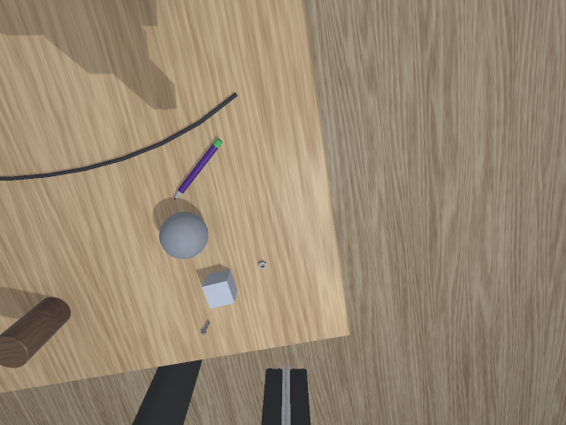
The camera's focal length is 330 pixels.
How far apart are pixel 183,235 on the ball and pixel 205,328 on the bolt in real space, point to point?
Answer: roughly 0.166 m
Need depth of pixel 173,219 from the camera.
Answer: roughly 0.377 m
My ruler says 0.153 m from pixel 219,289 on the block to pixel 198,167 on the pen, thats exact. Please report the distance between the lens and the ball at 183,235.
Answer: roughly 0.369 m
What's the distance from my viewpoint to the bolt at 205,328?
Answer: roughly 0.462 m
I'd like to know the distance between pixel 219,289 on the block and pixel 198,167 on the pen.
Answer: 0.153 m
